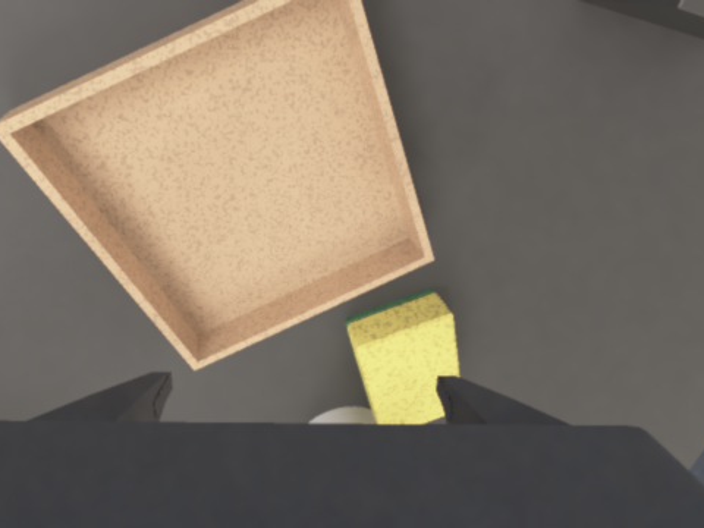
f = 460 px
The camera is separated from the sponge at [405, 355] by 33 cm.
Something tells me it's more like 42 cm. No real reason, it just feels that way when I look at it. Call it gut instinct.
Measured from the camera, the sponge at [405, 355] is 33 cm away.
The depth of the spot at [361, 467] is 7 cm.
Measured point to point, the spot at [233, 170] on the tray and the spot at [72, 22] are 10 cm apart.
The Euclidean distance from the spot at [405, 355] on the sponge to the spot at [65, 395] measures 24 cm.
